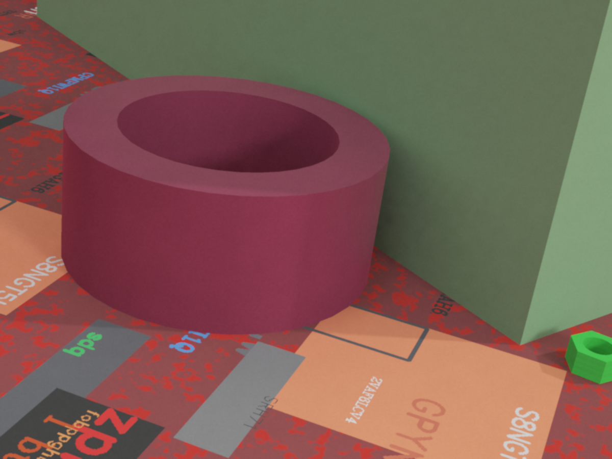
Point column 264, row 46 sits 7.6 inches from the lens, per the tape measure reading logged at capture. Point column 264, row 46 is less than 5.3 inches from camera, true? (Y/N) N
